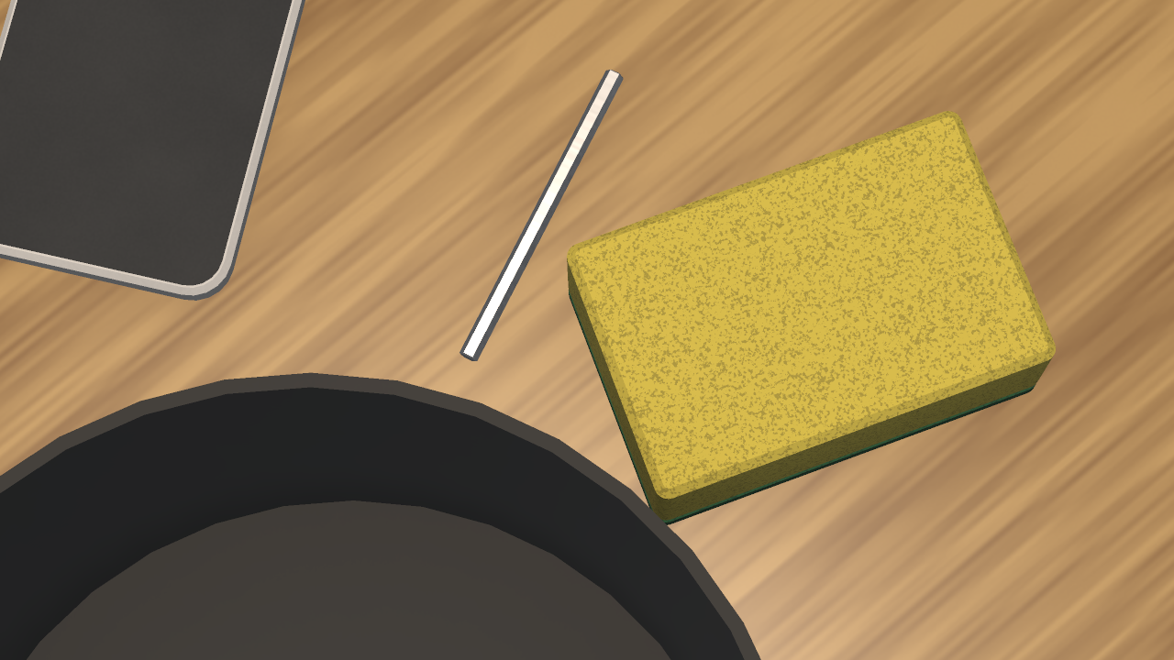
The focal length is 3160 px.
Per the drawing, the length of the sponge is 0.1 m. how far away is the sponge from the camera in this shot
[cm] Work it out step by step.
Real size: about 10.0 cm (as stated)
Edges: (605, 390), (1011, 241)
Size in the image = sqrt((1011 - 605)^2 + (390 - 241)^2) = 432 px
Distance = focal length * real size / size in the image = 3160 * 10.0 / 432 = 73.1 cm
